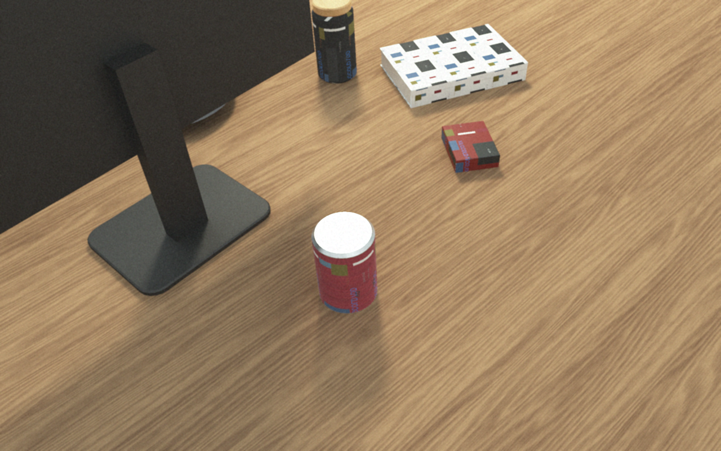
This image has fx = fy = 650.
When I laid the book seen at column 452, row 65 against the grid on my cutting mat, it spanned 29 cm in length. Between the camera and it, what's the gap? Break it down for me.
Physical span ~ 29.0 cm (from the question)
Opposite edges: (390, 79), (515, 51)
Apparent span = sqrt((515 - 390)**2 + (79 - 51)**2) = 128 px
Depth = focal length * physical span / apparent span = 650 * 29.0 / 128 = 147.3 cm
